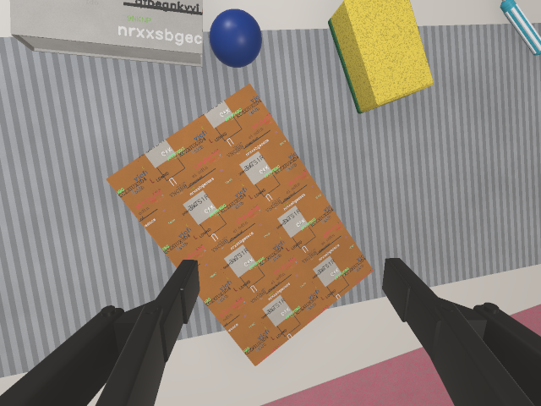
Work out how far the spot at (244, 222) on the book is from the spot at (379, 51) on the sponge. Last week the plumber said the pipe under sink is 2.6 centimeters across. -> They're about 18.5 centimeters apart.
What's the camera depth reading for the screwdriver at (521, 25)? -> Around 32.8 centimeters.
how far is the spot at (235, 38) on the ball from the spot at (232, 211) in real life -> I'd say 13.5 centimeters.
